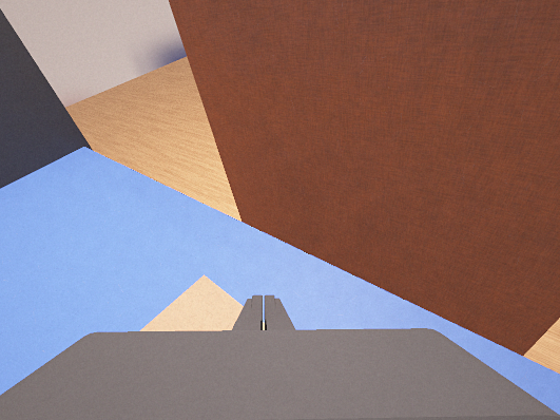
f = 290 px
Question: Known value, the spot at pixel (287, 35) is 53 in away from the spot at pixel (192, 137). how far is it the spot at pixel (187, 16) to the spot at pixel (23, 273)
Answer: 18.8 in

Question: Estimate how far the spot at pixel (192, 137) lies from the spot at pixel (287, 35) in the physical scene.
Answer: 53 in

